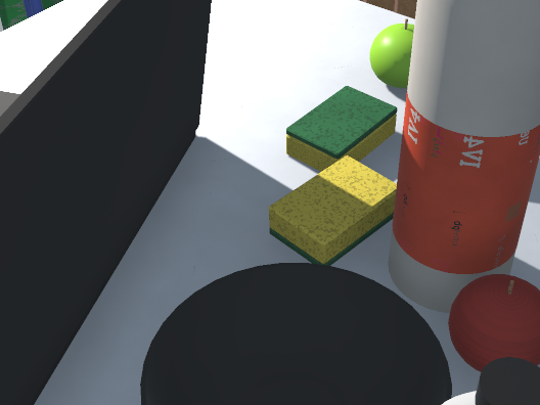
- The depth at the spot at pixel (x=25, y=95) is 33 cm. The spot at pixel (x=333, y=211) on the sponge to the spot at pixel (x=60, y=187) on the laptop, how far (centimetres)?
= 19.4
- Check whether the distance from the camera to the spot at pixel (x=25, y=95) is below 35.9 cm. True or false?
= True
